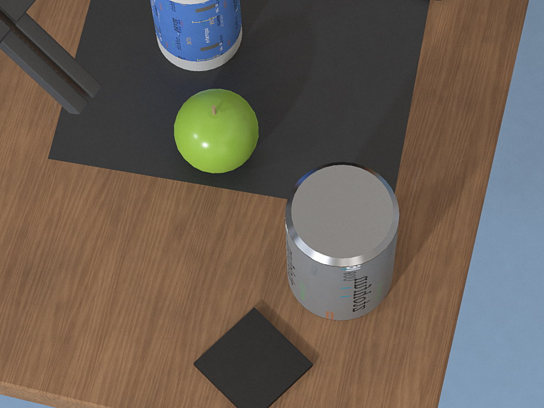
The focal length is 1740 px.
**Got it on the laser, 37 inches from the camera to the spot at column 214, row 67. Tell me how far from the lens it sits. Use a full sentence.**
The distance between the lens and the spot at column 214, row 67 is 37 inches.

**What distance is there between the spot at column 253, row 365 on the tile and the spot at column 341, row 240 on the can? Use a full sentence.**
The spot at column 253, row 365 on the tile and the spot at column 341, row 240 on the can are 3.7 inches apart.

